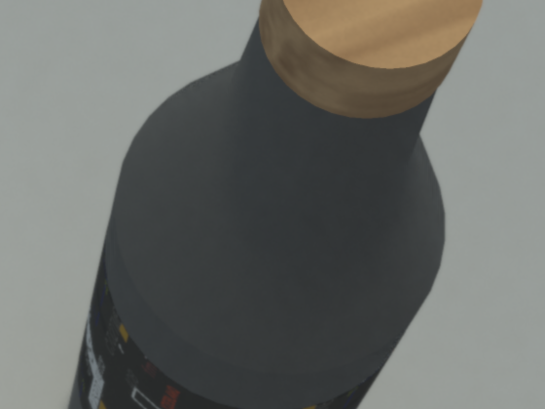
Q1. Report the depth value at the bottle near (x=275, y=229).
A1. 14.3 in.

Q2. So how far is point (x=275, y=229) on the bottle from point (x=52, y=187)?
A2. 7.5 in.

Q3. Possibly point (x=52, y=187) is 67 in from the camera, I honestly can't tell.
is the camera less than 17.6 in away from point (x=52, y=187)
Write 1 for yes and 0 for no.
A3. 0

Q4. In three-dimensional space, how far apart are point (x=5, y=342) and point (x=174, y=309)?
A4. 5.9 in.

